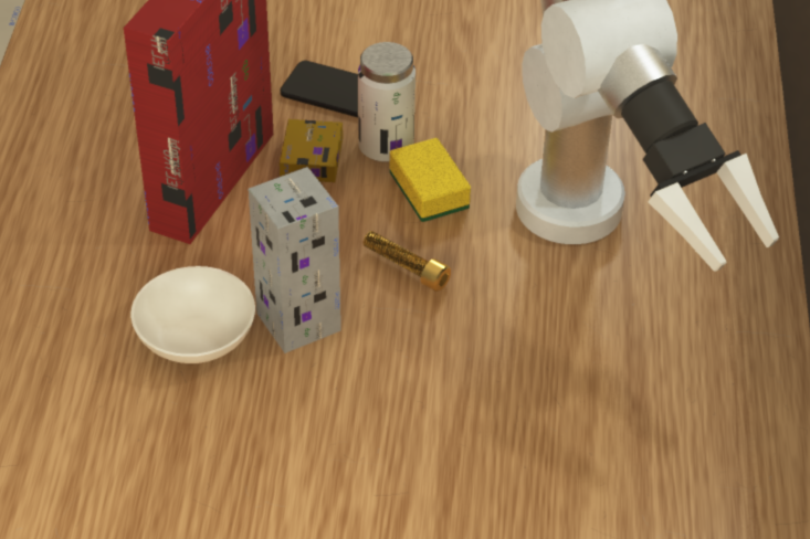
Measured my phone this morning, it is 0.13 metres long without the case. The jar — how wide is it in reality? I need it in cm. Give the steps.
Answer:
Depth ≈ 198.9 cm
Edge pixels: (358, 102), (413, 102)
Size in the image = 413 - 358 = 55 px
Focal length ≈ 1750 px
True size = depth × size in the image / focal length = 198.9 × 55 / 1750 = 6.3 cm
